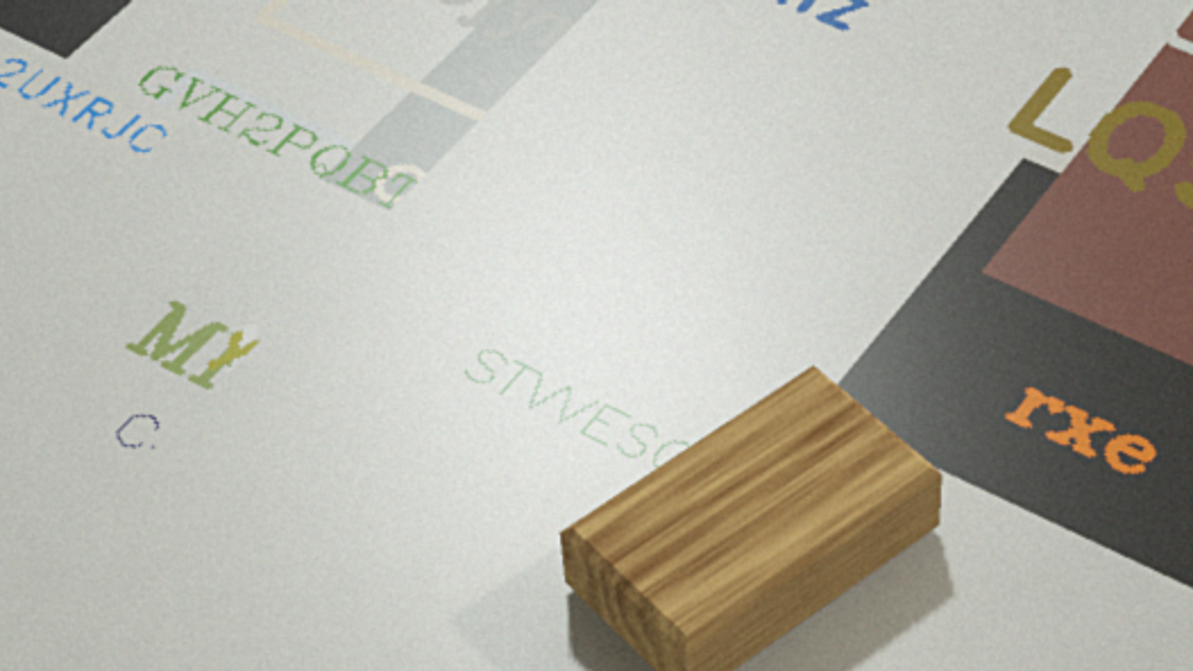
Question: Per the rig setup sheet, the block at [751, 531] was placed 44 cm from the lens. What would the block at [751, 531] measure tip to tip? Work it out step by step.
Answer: Depth: about 44.0 cm (your figure)
Edges: (611, 626), (887, 431)
Size in the image = sqrt((887 - 611)^2 + (626 - 431)^2) = 338 px
Focal length: about 2930 px
Real size = depth * size in the image / focal length = 44.0 * 338 / 2930 = 5.1 cm
